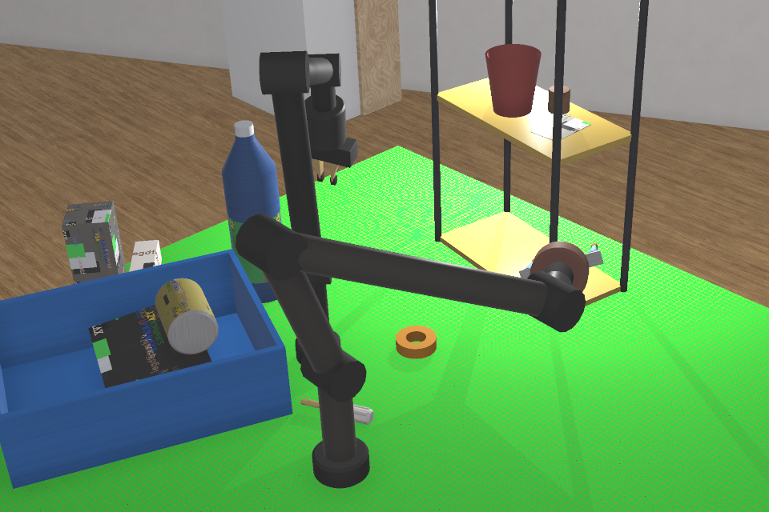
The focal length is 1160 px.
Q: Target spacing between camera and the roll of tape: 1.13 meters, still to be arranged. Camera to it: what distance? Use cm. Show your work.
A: Physical span ≈ 6.2 cm
Endpoints: (396, 342), (436, 342)
Apparent span = 436 - 396 = 40 px
Distance from the camera = focal length · physical span / apparent span = 1160 · 6.2 / 40 = 179.8 cm
